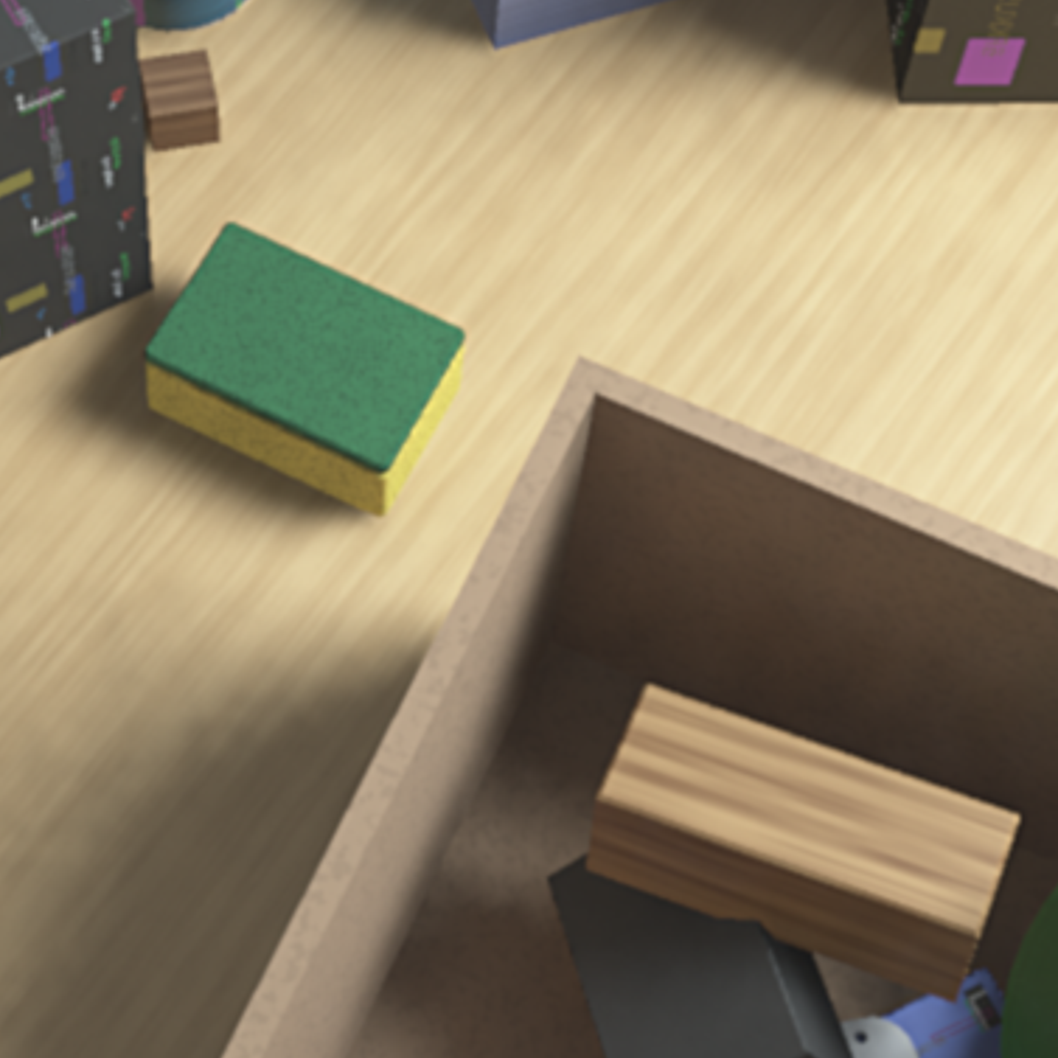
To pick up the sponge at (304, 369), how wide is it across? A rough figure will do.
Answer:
Measured across, the sponge at (304, 369) comes to 0.09 metres.
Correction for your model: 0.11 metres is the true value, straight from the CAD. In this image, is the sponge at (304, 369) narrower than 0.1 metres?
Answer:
No.
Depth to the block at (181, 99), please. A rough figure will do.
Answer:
The scene depth at the block at (181, 99) is 1.34 metres.
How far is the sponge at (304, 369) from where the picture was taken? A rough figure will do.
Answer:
In camera coordinates, the sponge at (304, 369) has a depth of 1.27 metres.
